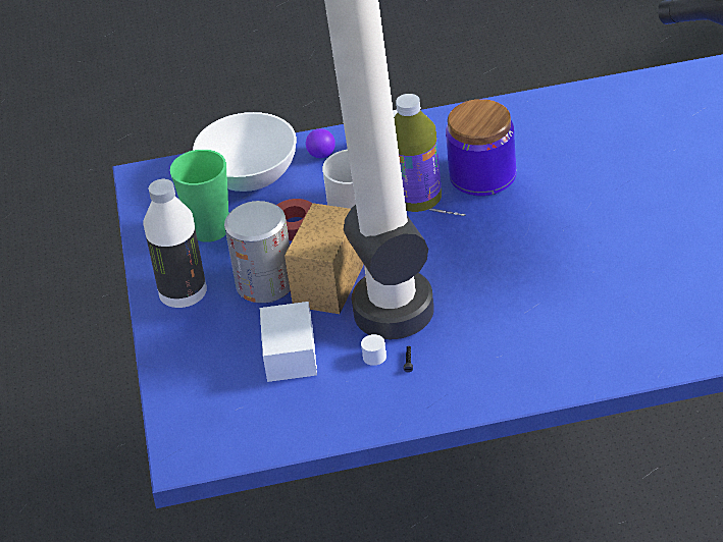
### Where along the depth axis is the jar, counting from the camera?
Roughly 2.4 m.

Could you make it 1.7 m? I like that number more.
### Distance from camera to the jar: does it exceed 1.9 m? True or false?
True.

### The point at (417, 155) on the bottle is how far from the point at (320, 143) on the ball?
Roughly 0.2 m.

